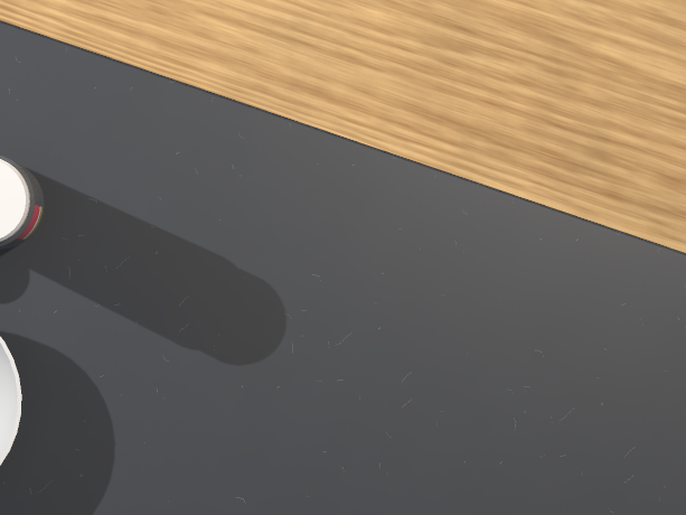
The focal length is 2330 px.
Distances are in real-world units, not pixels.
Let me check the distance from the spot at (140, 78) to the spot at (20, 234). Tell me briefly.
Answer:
About 0.18 metres apart.
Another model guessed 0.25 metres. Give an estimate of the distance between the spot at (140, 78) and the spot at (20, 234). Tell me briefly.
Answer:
About 0.18 metres.
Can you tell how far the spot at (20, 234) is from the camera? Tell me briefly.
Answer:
The depth is 1.64 metres.
